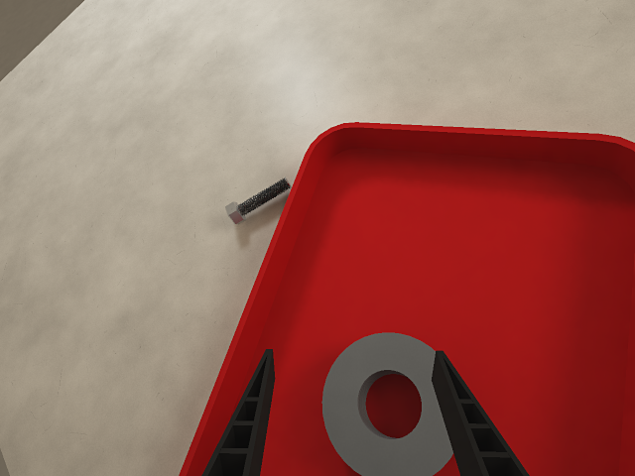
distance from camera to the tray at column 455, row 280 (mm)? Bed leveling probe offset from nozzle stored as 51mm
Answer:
around 227mm
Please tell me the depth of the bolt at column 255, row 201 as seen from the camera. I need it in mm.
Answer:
around 291mm
